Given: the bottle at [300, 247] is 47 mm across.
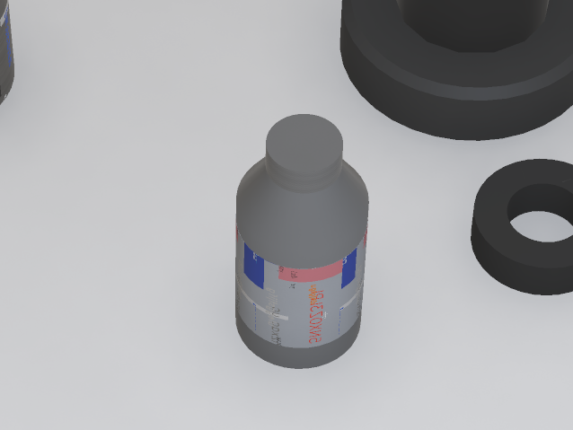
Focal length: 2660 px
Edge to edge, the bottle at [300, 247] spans 47 mm.
